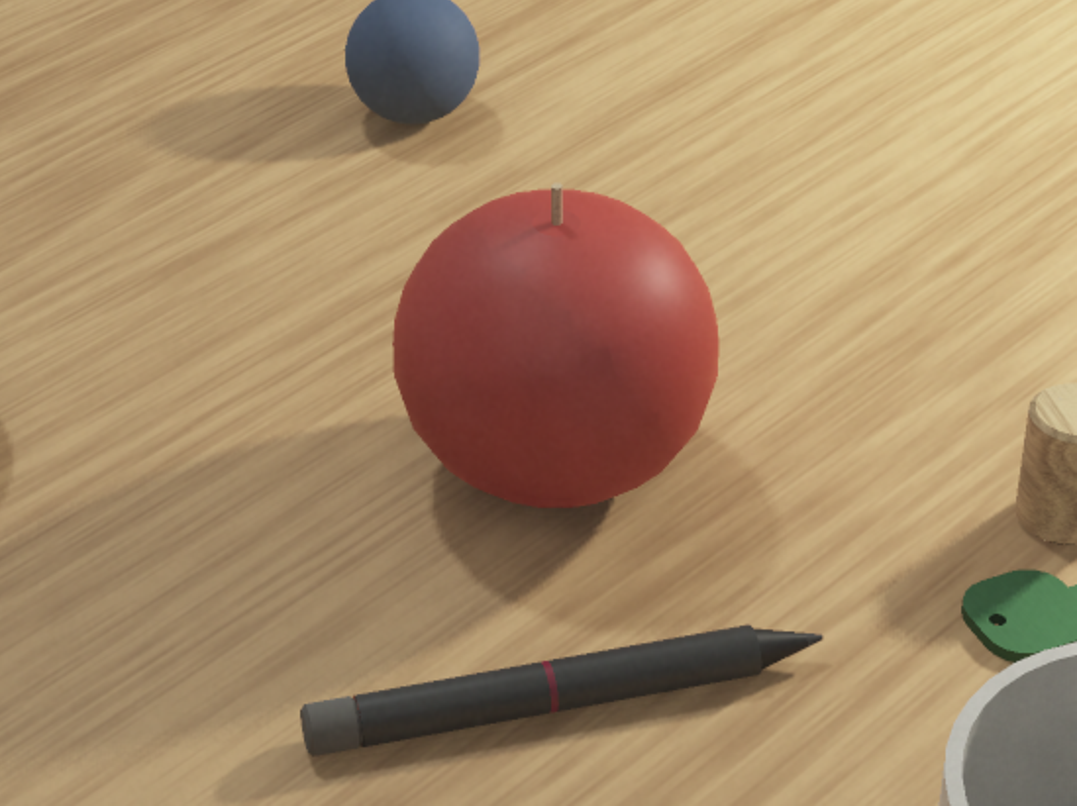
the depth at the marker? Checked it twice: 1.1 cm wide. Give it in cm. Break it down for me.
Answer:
Actual span = 1.1 cm (given)
Edges: (558, 660), (567, 708)
Span in pixels = √((567 - 558)² + (708 - 660)²) = 49 px
Focal length ≈ 2720 px
Depth = focal length × actual span / span in pixels = 2720 × 1.1 / 49 = 61.1 cm
